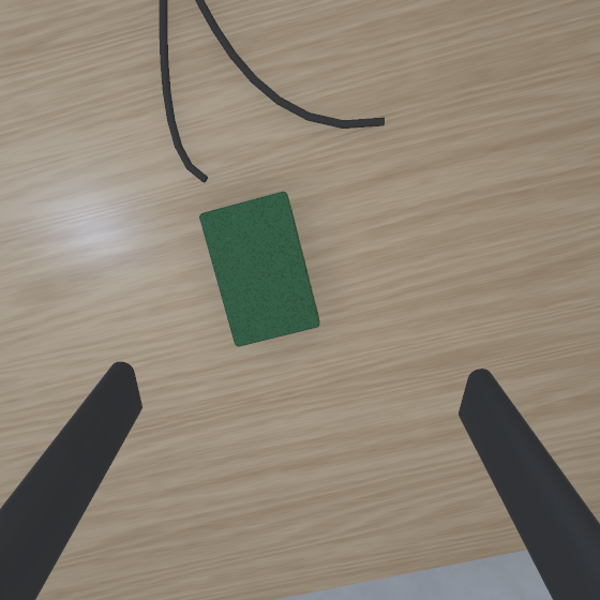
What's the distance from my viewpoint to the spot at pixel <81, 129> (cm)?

29.4 centimeters.

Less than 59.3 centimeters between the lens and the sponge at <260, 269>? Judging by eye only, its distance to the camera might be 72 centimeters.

Yes.

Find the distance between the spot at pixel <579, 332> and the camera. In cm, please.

30.1 centimeters.

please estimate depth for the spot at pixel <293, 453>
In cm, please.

31.9 centimeters.

